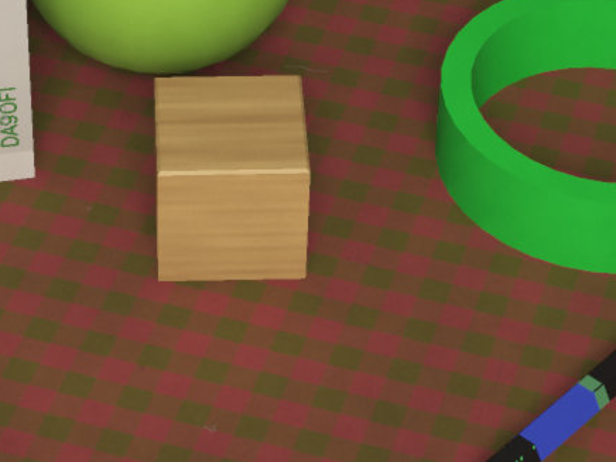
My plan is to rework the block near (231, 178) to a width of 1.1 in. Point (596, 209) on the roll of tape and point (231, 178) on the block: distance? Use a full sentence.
The segment joining point (596, 209) on the roll of tape and point (231, 178) on the block has a length of 3.7 in.
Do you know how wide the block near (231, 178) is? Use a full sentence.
The block near (231, 178) has a width of 1.5 in.
